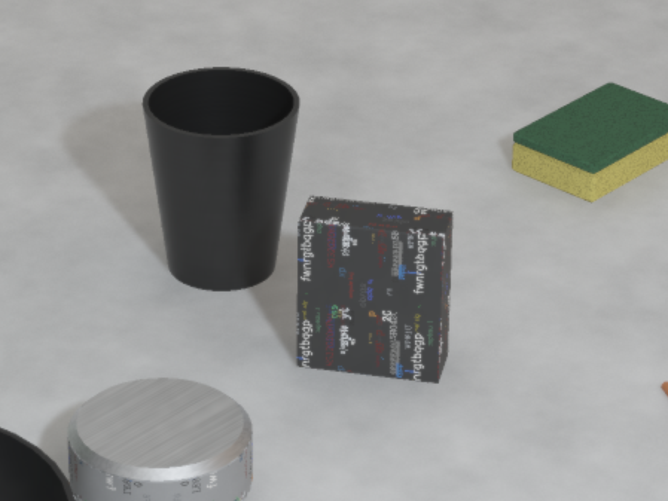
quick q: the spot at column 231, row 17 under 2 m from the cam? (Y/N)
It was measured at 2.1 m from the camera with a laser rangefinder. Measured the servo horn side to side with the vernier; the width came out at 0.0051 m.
N.

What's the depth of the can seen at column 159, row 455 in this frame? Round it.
1.6 m.

